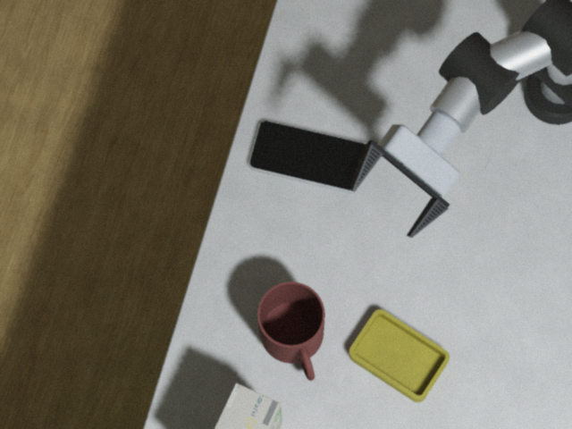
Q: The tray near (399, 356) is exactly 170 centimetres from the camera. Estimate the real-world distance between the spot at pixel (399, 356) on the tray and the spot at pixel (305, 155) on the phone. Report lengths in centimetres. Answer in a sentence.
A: The 3D distance between the spot at pixel (399, 356) on the tray and the spot at pixel (305, 155) on the phone comes to 29 centimetres.
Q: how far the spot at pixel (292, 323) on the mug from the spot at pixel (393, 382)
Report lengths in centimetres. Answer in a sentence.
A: The vector from the spot at pixel (292, 323) on the mug to the spot at pixel (393, 382) has a length of 15 centimetres.
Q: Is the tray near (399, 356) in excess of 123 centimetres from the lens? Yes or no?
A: yes
